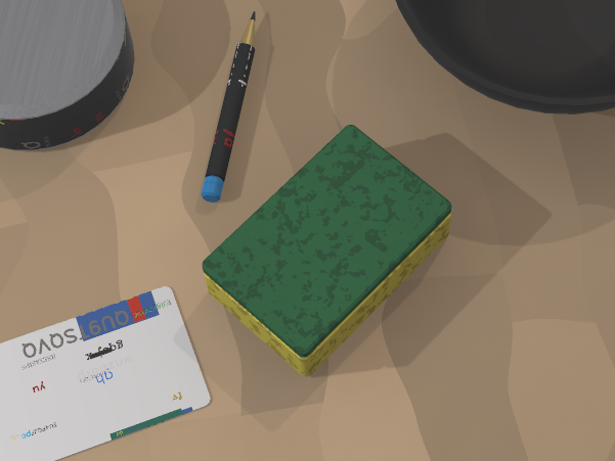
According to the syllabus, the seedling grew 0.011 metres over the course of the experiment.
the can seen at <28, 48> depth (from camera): 0.621 metres
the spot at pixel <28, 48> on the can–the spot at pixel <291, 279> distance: 0.149 metres
